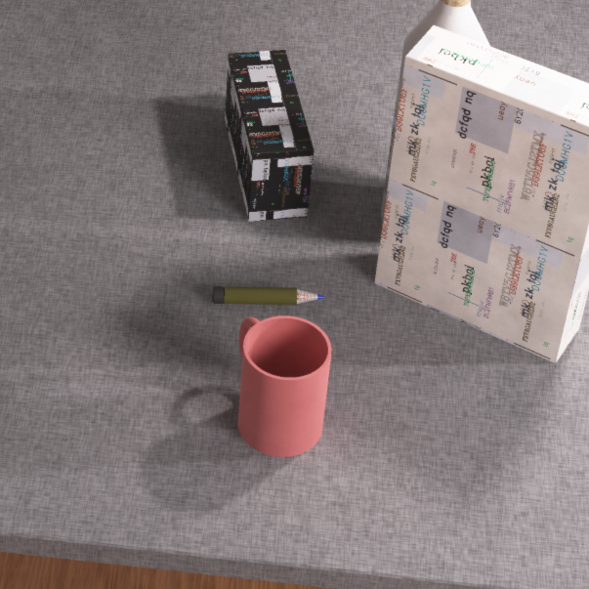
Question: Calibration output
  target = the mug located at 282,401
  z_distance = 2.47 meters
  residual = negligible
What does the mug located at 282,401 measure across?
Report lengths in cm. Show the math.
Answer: Depth ≈ 247.0 cm (from the question)
Edge pixels: (240, 385), (326, 387)
Size in pixels = √((326 - 240)² + (387 - 385)²) = 86 px
Focal length ≈ 1890 px
Real size = depth · size in pixels / focal length = 247.0 · 86 / 1890 = 11.2 cm
